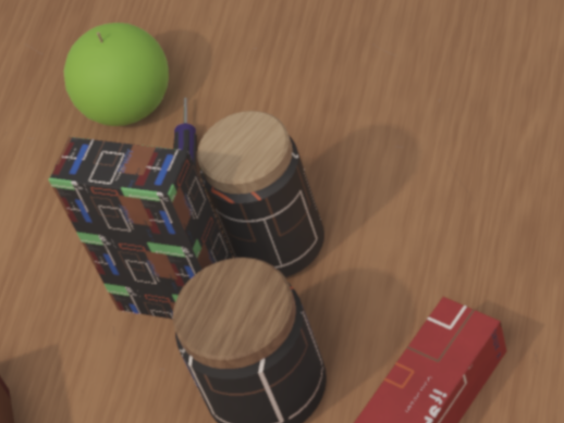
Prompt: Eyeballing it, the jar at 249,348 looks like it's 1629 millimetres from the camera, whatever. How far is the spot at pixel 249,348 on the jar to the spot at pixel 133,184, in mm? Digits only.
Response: 135

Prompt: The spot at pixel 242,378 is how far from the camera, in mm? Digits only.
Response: 1075

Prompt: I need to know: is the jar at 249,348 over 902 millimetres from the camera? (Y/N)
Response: Y

